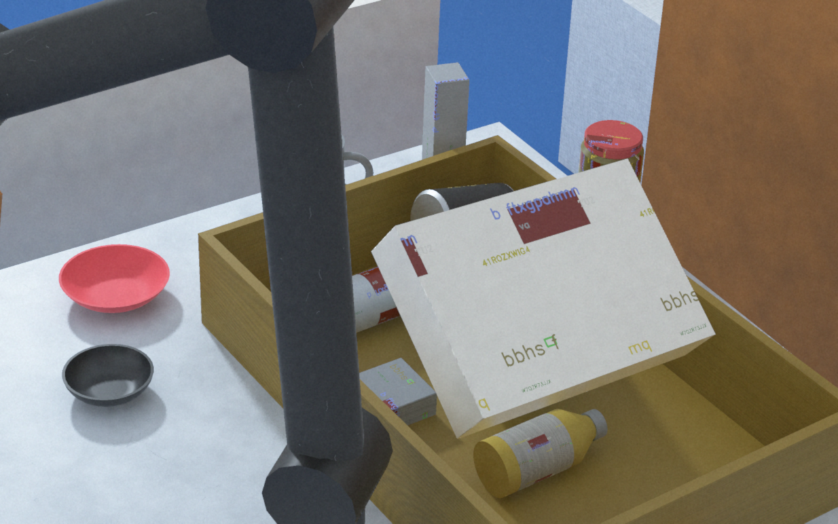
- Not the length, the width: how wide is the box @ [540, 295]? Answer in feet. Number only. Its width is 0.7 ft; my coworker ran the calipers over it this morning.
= 0.7
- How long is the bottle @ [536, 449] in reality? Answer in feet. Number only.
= 0.5
